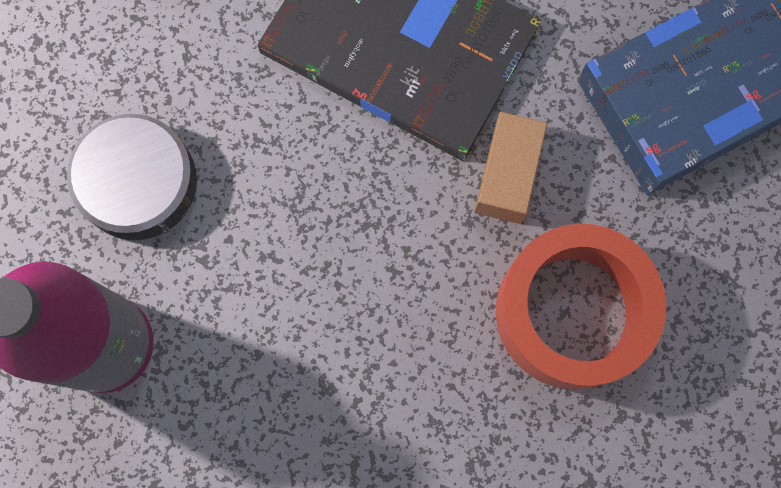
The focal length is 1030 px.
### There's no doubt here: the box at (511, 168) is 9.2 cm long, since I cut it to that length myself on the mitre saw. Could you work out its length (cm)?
9.2

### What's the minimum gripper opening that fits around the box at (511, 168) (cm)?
4.4

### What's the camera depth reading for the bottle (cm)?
72.4

